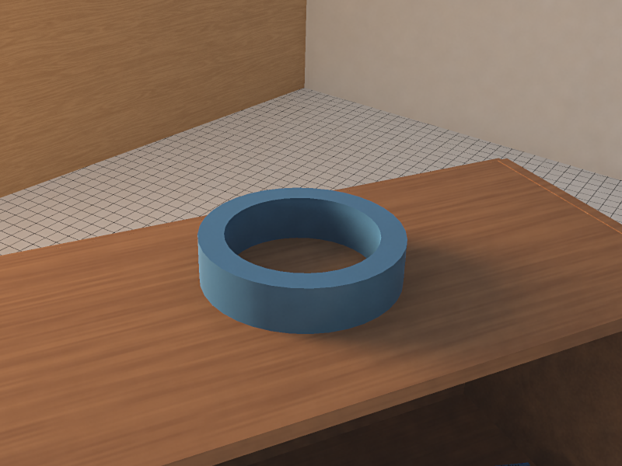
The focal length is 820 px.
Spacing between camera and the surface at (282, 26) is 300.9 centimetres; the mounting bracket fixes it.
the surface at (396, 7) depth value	282.8 centimetres
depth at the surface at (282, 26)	300.9 centimetres
